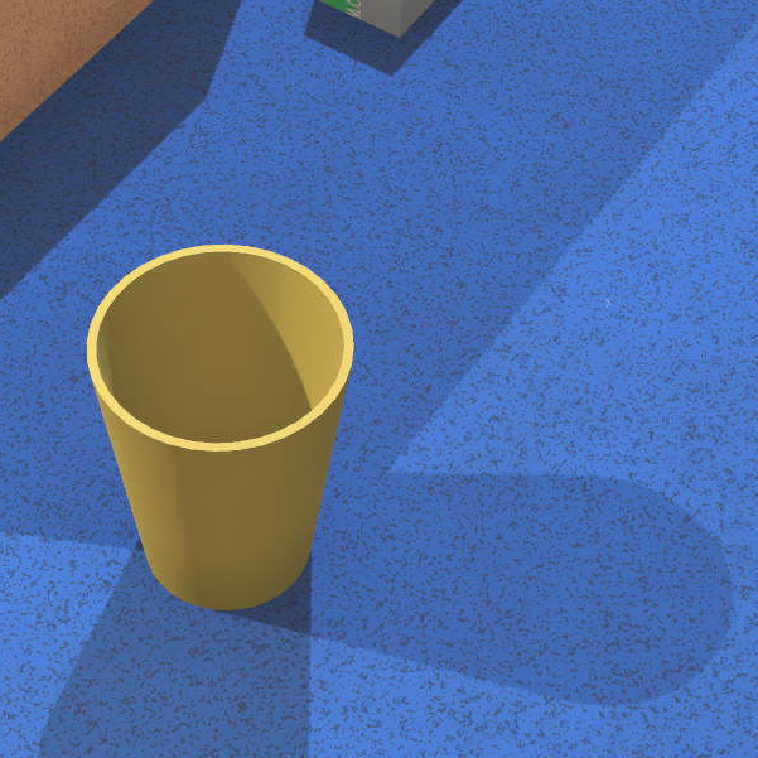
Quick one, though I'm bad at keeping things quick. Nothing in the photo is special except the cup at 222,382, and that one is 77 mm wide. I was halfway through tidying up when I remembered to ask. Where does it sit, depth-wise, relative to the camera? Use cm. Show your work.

Real size = 7.7 cm (as stated)
Opposite edges: (116, 458), (346, 388)
Size in pixels = √((346 - 116)² + (458 - 388)²) = 240 px
Focal length ≈ 2260 px
Depth = focal length × real size / size in pixels = 2260 × 7.7 / 240 = 72.5 cm
